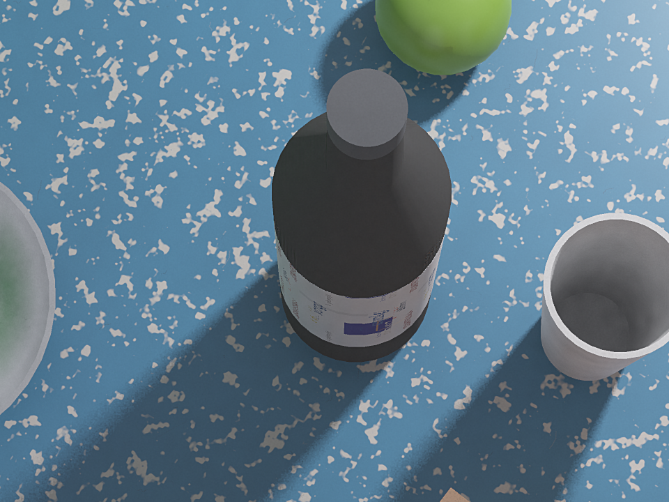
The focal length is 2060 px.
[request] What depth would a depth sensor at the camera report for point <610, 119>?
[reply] 106.8 centimeters
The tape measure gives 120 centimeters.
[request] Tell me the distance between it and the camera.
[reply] 120 centimeters
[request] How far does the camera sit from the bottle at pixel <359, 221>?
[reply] 92.7 centimeters
